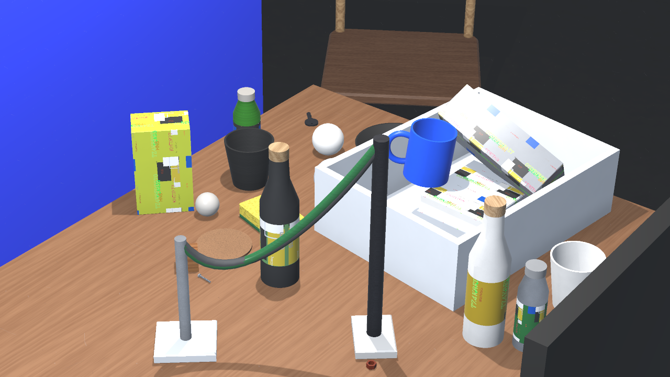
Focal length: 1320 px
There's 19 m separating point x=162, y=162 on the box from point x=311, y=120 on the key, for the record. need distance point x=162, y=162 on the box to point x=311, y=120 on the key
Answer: I think there's been a mix-up: it looks like 0.41 m, not 19 m.
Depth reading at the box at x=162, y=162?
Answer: 2.14 m
